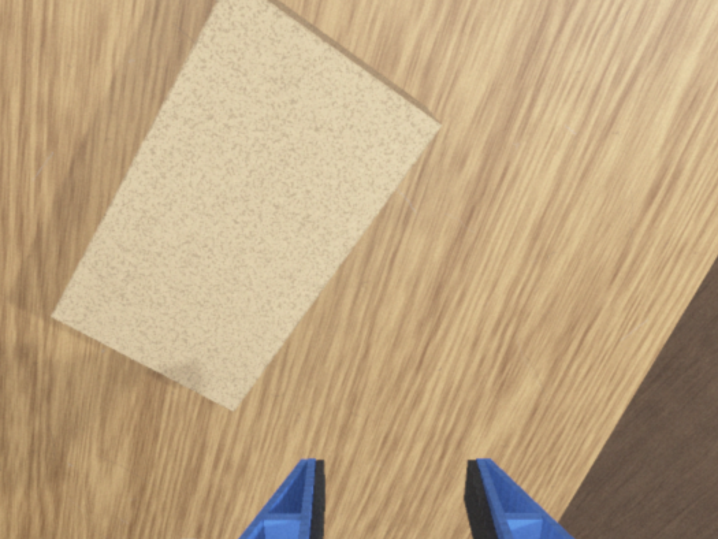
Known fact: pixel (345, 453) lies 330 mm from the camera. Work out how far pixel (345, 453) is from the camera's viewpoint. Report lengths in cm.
It's 33 cm away.
